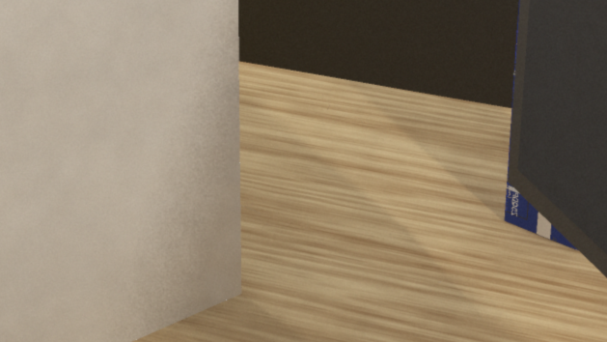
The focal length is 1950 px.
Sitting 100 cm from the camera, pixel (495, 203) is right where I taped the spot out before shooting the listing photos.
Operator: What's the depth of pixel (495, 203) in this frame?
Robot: You said it's 100 cm.
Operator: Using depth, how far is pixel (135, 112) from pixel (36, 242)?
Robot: 7 cm
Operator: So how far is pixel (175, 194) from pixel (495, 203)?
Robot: 20.2 cm
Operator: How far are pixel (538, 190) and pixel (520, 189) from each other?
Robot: I get 1.6 cm.
